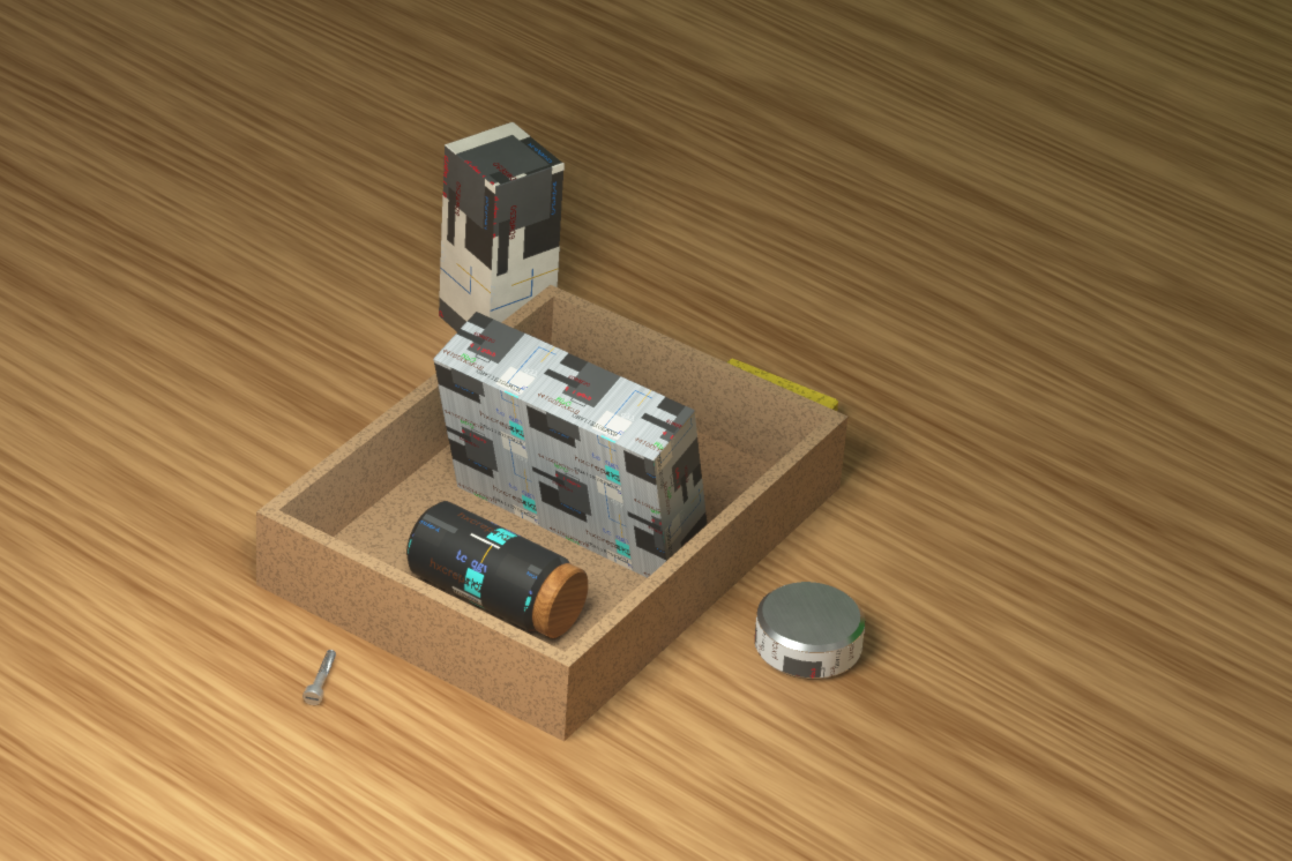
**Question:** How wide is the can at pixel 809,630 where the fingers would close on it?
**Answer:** approx. 0.08 metres

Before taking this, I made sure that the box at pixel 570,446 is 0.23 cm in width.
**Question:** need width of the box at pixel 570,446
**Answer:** It looks closer to 0.23 metres, so I'd double-check that 0.23 cm.

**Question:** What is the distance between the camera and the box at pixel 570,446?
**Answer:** approx. 2.93 metres

